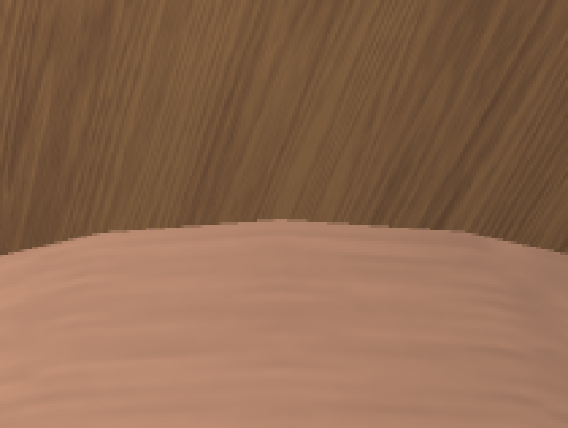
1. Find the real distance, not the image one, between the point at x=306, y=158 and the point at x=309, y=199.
Straight line: 24 mm.
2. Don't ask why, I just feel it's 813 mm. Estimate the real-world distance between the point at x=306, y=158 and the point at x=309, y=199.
I get 24 mm.
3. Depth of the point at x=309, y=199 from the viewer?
Close to 450 mm.
